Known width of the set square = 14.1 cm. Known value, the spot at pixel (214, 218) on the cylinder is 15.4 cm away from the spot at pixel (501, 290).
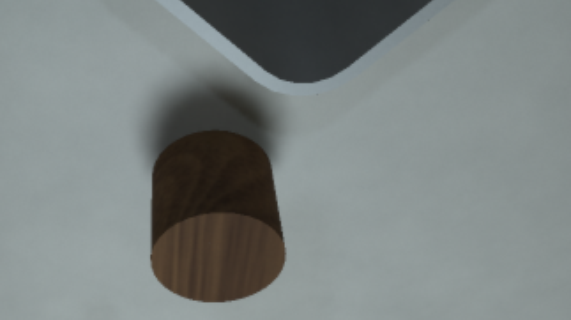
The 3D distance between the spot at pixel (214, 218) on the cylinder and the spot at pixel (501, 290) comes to 15.4 cm.
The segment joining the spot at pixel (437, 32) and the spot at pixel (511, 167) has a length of 6.7 cm.
